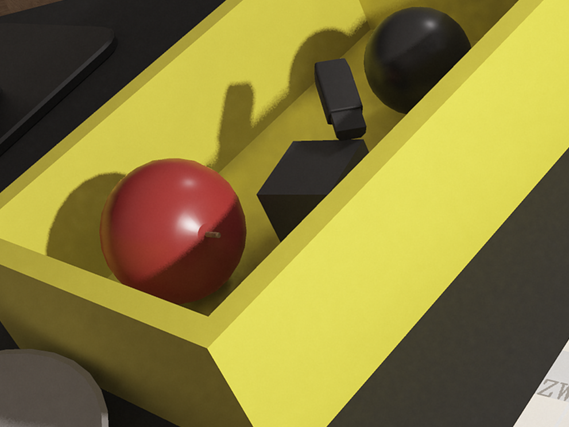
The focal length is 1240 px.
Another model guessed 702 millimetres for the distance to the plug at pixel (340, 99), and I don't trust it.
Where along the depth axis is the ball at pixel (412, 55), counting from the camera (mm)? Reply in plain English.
About 620 millimetres.
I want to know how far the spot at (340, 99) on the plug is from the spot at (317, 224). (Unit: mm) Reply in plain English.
I get 119 millimetres.
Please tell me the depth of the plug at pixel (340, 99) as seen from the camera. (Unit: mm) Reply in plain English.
Somewhere near 594 millimetres.
